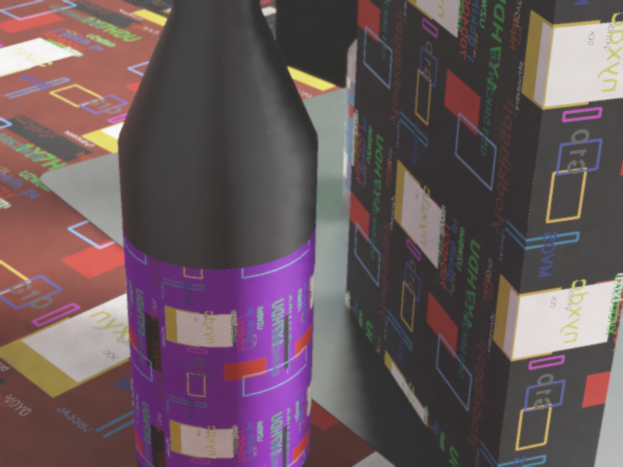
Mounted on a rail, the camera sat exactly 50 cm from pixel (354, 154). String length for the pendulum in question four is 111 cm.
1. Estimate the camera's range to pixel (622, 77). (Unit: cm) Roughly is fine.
35
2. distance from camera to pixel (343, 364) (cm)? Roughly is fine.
50
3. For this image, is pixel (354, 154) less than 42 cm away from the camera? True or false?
False
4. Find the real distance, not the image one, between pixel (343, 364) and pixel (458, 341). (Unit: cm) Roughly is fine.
9
